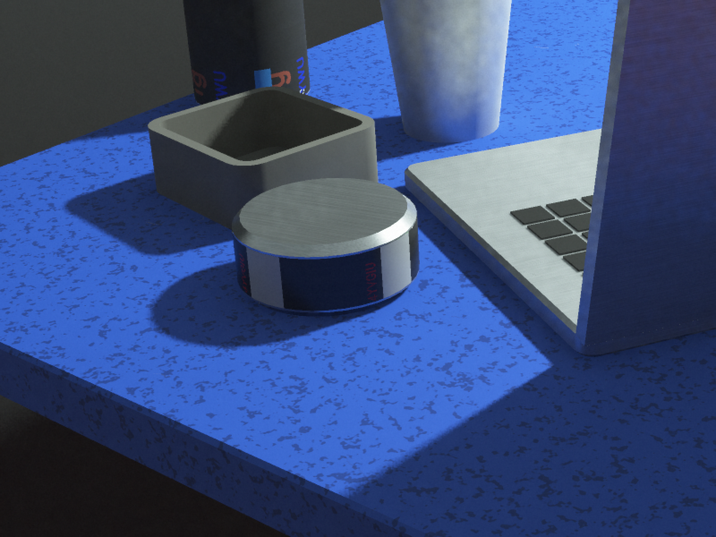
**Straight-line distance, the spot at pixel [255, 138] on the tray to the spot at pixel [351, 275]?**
~22 cm

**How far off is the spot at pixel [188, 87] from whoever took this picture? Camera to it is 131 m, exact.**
About 131 cm, going by the photo. Is 131 m a typo?

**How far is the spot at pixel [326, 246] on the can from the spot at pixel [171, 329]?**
~8 cm

